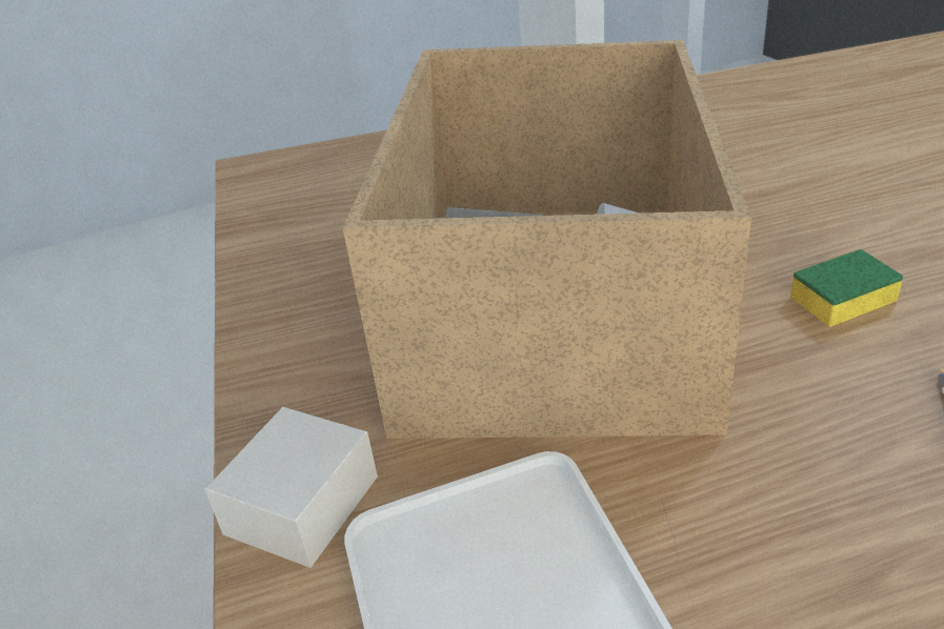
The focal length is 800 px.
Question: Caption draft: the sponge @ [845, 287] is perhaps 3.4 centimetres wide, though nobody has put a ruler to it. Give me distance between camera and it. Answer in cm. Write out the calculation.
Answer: Physical span ≈ 6.7 cm
Endpoints: (836, 258), (857, 316)
Apparent span = √((857 − 836)² + (316 − 258)²) = 62 px
Distance from the camera = focal length × physical span ÷ apparent span = 800 × 6.7 ÷ 62 = 86.5 cm
